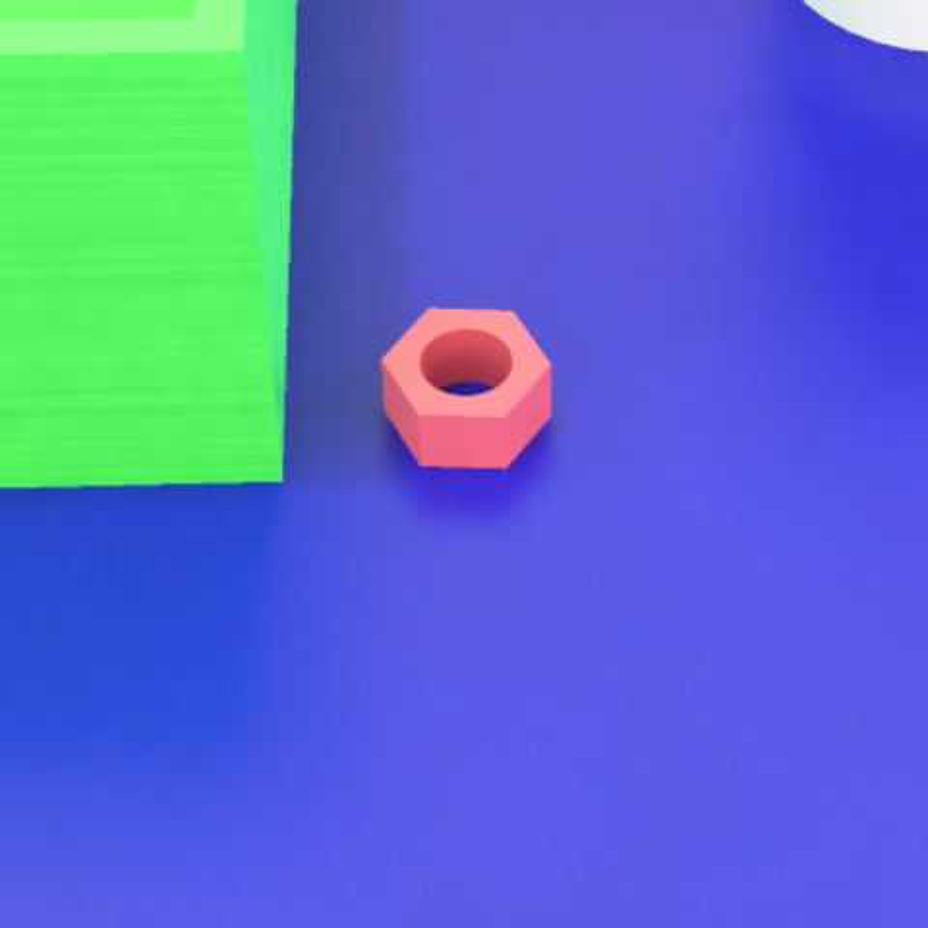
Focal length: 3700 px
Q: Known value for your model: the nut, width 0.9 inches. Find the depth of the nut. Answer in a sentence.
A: Relative to the camera, the nut sits at a depth of 20.4 inches.
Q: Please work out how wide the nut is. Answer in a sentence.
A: The physical width of the nut comes out to 0.9 inches.
